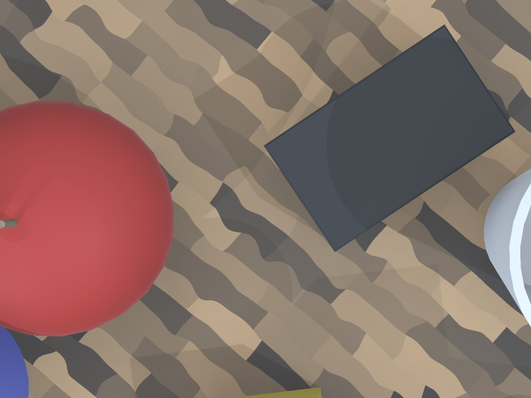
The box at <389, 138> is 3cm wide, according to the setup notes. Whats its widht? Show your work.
True span ~ 3.0 cm (your figure)
Answer: 3.0 cm
